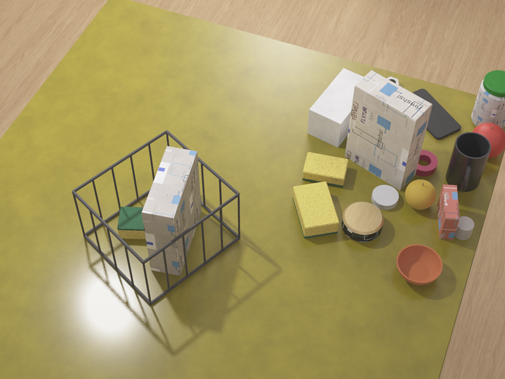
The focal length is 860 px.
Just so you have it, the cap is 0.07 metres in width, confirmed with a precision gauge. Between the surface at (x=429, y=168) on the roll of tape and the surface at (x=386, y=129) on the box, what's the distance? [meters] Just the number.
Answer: 0.22
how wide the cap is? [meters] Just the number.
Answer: 0.07
